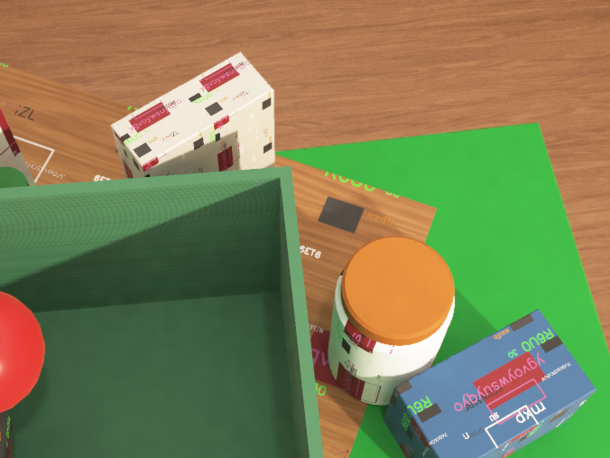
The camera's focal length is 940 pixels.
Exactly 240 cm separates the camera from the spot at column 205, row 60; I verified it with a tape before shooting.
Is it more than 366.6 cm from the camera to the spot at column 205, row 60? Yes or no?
no

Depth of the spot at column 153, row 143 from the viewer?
68.6 cm

